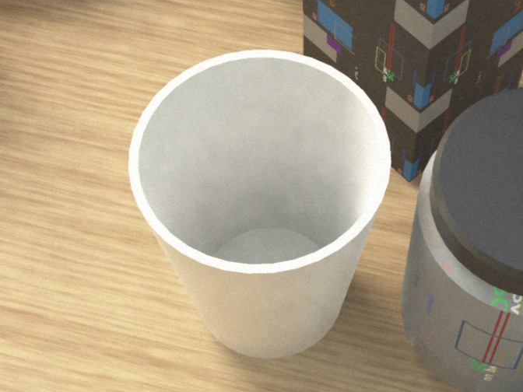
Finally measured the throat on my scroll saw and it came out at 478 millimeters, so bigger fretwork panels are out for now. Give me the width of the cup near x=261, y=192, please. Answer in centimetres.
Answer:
8.3 cm
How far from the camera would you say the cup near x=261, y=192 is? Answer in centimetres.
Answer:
44.6 cm
